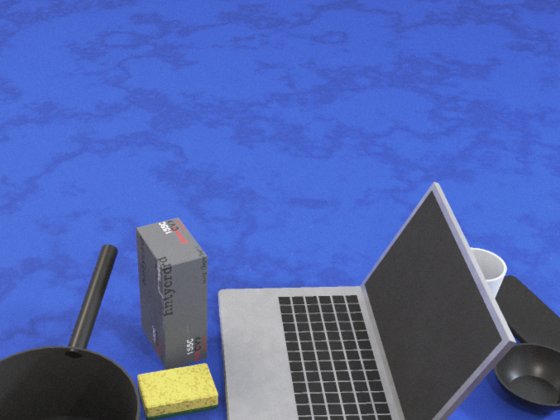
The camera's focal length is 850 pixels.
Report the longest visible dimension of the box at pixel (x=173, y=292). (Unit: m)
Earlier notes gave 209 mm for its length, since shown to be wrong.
0.193 m
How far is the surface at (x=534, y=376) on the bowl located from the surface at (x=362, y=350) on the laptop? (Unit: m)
0.216 m
